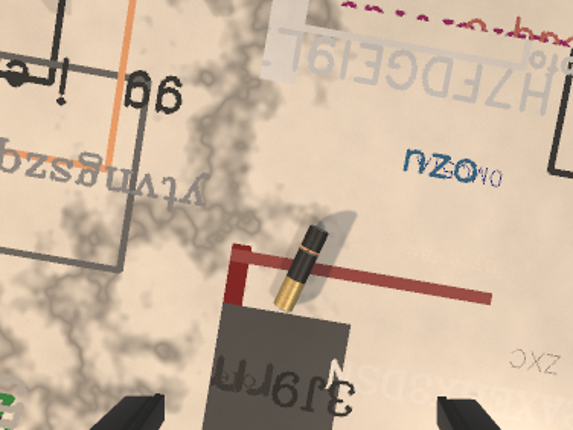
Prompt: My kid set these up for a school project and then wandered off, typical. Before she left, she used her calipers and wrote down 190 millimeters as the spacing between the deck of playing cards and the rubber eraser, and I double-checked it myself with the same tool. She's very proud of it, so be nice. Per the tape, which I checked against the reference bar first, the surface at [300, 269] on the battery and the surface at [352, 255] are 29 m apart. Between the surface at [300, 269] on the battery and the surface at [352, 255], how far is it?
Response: About 29 millimeters, going by the photo. Is 29 m a typo?

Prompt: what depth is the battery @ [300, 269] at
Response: Approximately 295 millimeters.

